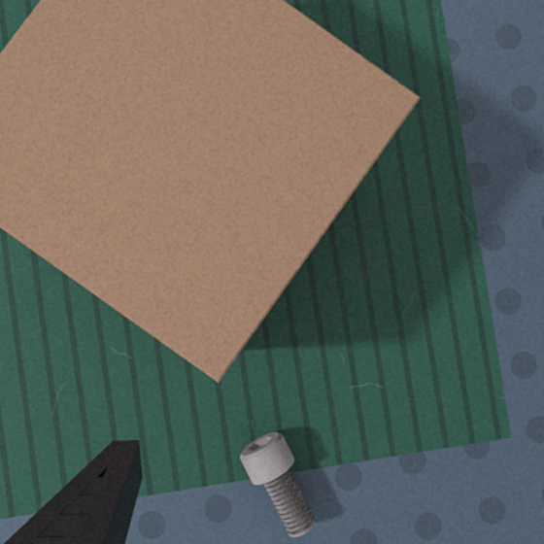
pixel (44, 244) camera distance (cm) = 17.8
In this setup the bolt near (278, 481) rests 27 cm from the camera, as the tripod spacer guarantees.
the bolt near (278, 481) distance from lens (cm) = 27
